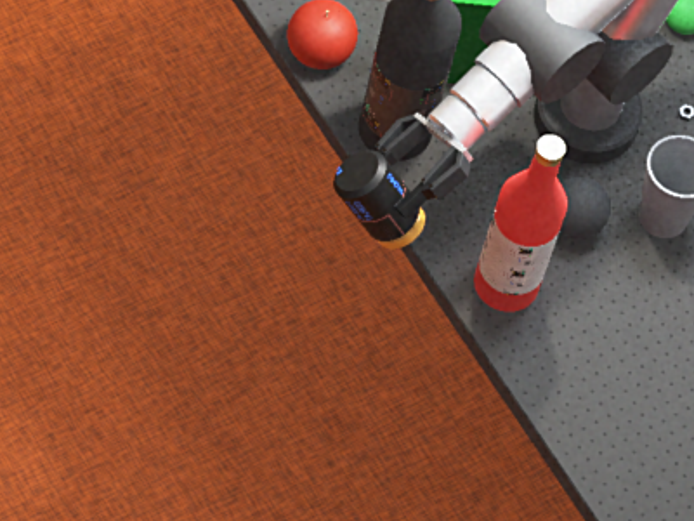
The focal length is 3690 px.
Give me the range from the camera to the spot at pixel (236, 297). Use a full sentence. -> The distance between the lens and the spot at pixel (236, 297) is 511 centimetres.
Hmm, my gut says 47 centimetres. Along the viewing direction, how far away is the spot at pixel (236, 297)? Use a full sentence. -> The distance between the lens and the spot at pixel (236, 297) is 511 centimetres.
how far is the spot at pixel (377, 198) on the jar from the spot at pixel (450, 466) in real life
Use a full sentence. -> The spot at pixel (377, 198) on the jar and the spot at pixel (450, 466) are 104 centimetres apart.
